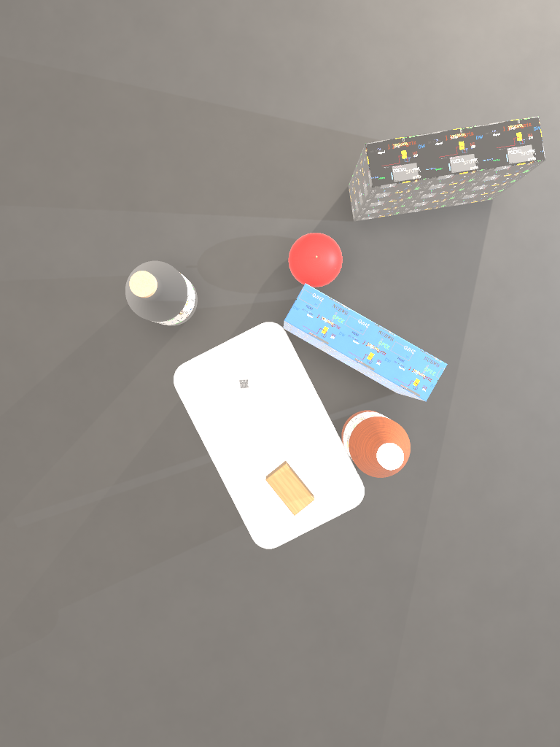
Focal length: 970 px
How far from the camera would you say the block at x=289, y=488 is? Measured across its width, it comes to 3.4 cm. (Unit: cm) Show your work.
Actual size = 3.4 cm (from the question)
Opposite edges: (279, 496), (300, 479)
Apparent size = √((300 − 279)² + (496 − 479)²) = 27 px
Depth = focal length × actual size / apparent size = 970 × 3.4 / 27 = 122.1 cm
